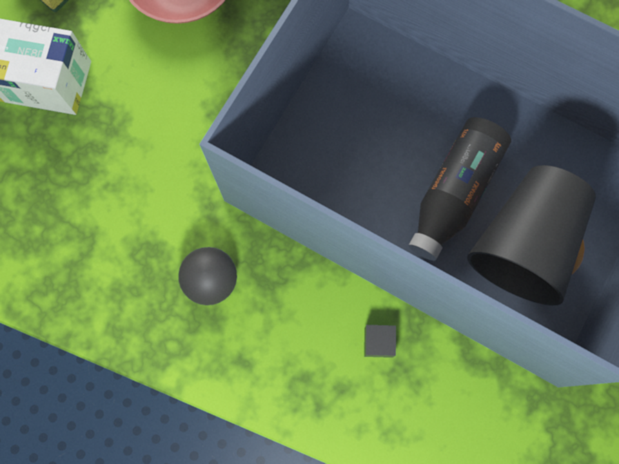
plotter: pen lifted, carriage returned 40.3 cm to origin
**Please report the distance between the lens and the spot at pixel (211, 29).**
Maybe 81.6 cm.

